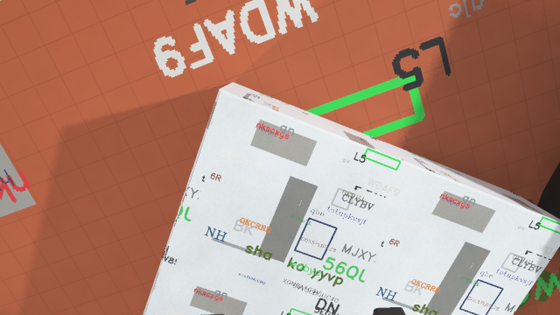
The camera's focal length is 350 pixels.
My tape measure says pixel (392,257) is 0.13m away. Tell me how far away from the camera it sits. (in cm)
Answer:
13 cm
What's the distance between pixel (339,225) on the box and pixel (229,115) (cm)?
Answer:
5.5 cm
